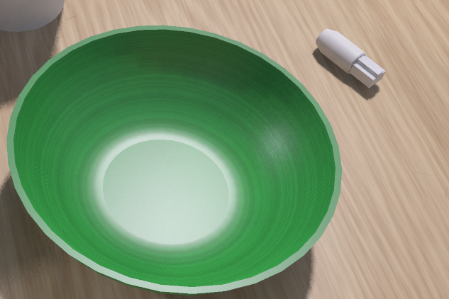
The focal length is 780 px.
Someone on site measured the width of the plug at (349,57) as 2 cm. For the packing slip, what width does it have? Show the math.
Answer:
Real size = 2.0 cm (as stated)
Answer: 2.0 cm
